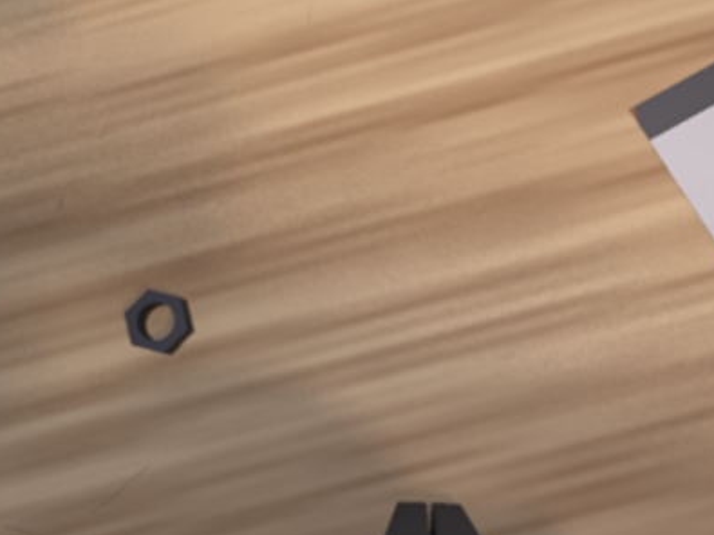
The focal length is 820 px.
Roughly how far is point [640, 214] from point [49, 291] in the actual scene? Straight line: 0.102 m.
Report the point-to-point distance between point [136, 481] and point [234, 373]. Estimated: 0.024 m.
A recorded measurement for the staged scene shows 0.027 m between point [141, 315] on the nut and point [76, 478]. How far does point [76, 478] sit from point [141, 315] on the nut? From what you told me, 0.027 m.
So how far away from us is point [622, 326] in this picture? The camera is 0.126 m from point [622, 326].
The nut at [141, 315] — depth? 0.128 m.
